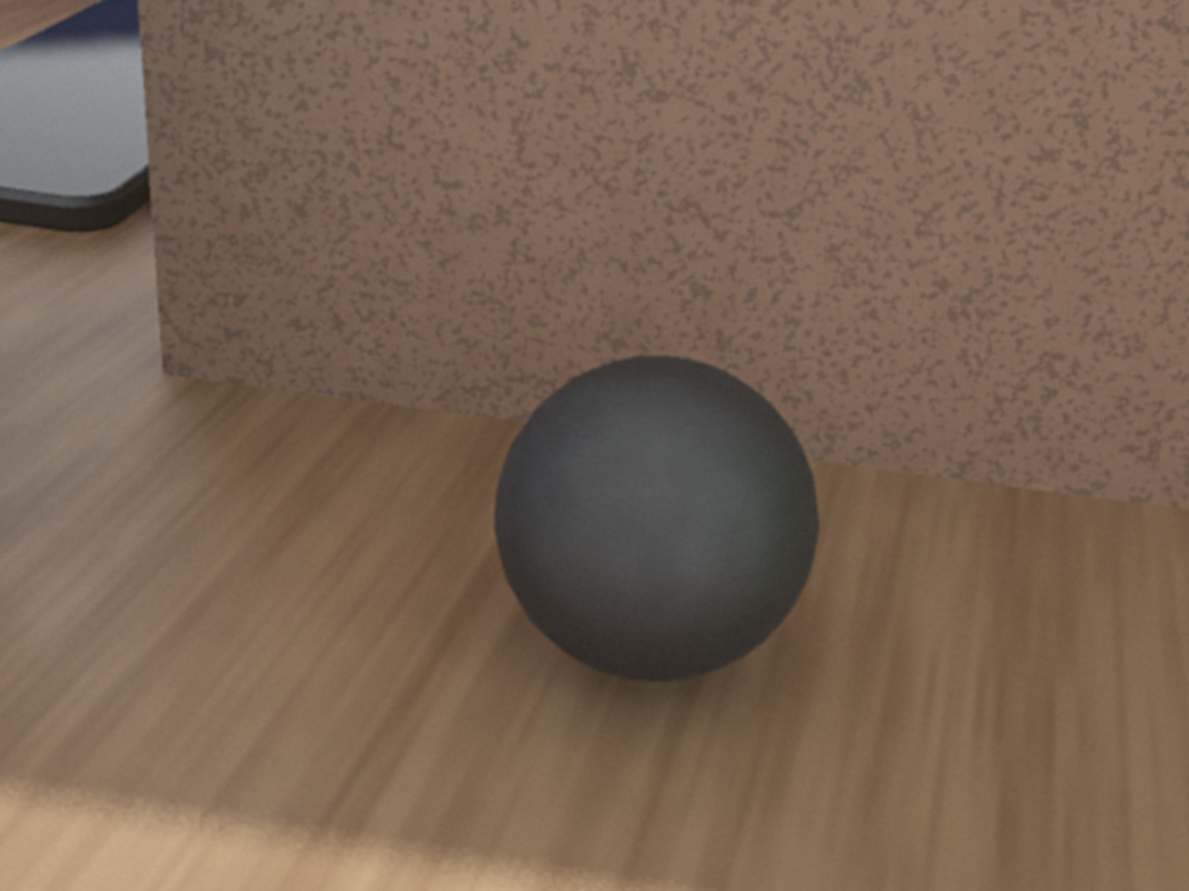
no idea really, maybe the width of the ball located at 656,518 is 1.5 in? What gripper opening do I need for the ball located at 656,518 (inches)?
1.6
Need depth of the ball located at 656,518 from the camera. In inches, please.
7.1
